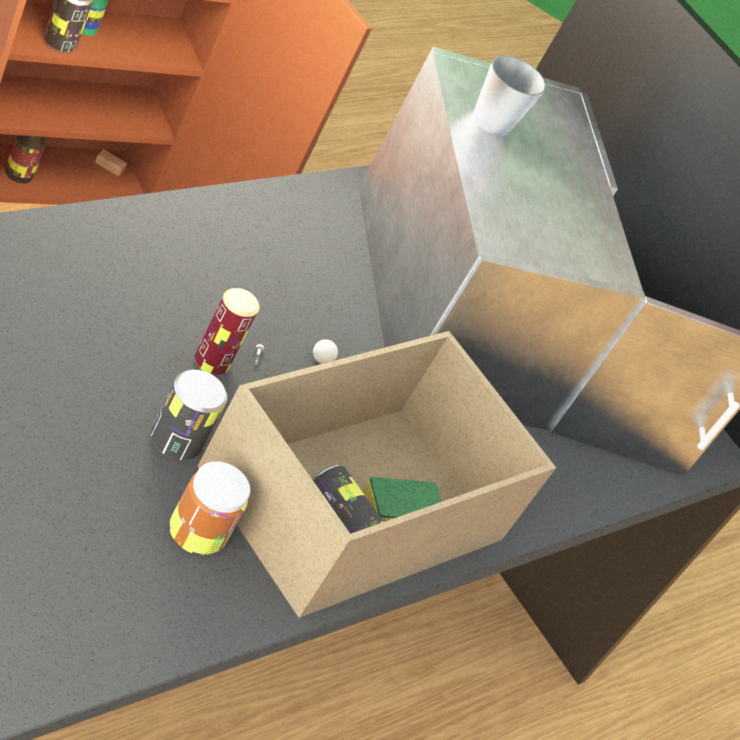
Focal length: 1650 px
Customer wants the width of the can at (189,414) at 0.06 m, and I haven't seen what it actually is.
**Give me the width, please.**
About 0.07 m.

